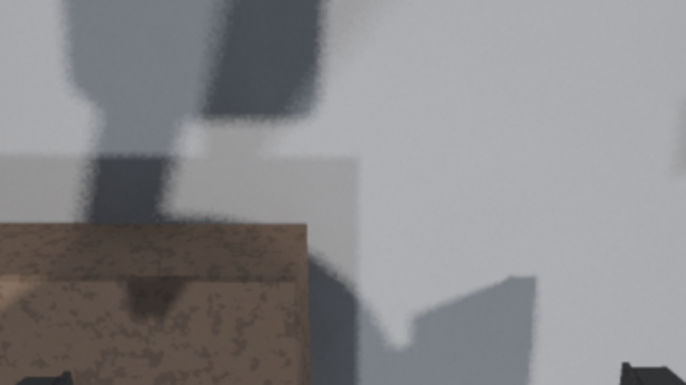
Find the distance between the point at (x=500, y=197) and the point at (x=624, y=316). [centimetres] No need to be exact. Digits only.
4
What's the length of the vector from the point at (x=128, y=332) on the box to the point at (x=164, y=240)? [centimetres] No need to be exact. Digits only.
2
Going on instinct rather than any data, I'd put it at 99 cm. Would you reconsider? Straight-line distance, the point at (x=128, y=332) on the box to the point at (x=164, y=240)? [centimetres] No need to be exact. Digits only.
2
